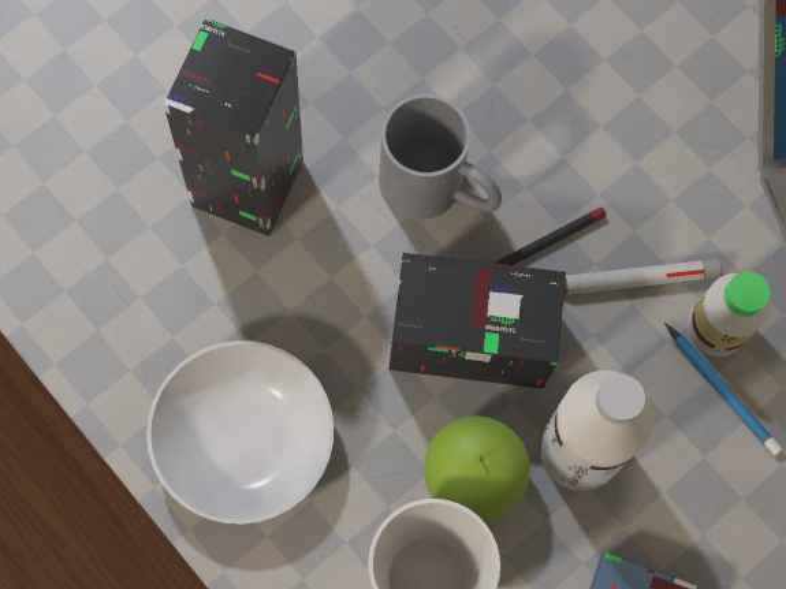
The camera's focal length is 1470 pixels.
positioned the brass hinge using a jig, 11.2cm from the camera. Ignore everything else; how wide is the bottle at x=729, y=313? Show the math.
Depth ≈ 107.4 cm
Edge pixels: (708, 291), (752, 334)
Apparent size = √((752 − 708)² + (334 − 291)²) = 62 px
Physical size = depth × apparent size / focal length = 107.4 × 62 / 1470 = 4.5 cm
